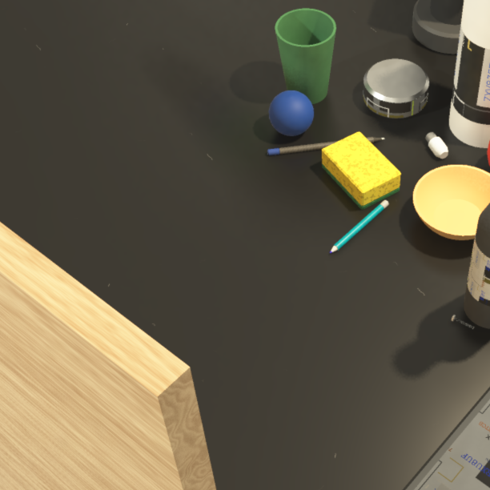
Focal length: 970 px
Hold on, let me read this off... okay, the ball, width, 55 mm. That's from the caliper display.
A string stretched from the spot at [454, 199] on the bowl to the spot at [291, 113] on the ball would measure 229 mm.
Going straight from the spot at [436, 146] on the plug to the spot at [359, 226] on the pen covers 159 mm.
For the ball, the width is 55 mm.
